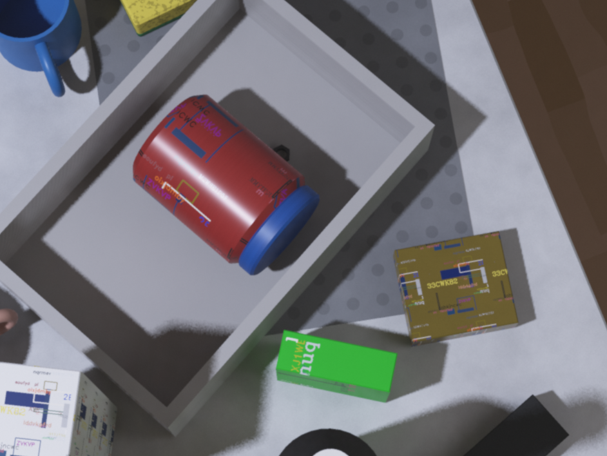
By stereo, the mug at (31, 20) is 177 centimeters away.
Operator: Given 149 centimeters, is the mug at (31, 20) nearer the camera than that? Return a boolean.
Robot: false
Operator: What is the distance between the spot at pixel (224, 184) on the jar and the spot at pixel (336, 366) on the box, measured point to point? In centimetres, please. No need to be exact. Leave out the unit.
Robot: 20
